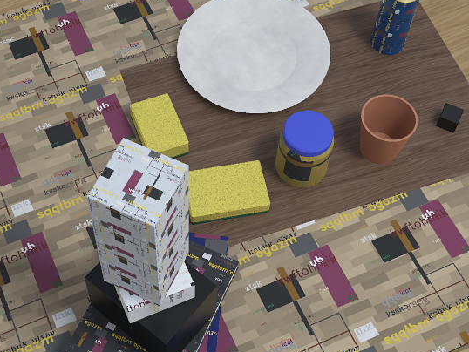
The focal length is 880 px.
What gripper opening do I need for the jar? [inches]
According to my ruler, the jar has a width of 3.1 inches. 3.1
